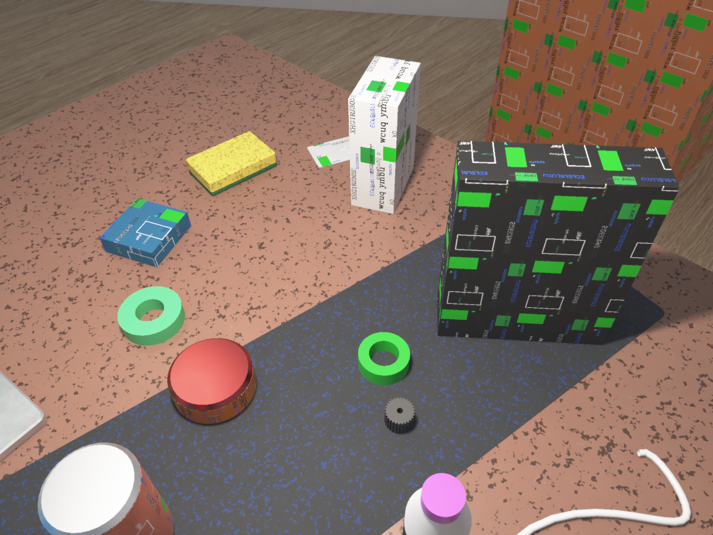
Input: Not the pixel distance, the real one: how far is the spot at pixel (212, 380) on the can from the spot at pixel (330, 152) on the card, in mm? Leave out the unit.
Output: 429
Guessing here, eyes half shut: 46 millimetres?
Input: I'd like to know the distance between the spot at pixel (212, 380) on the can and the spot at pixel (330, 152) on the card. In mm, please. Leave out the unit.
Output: 429
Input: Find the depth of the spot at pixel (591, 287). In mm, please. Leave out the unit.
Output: 585
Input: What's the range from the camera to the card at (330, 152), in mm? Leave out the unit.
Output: 894
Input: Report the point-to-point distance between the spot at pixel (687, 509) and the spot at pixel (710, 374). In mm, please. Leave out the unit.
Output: 163
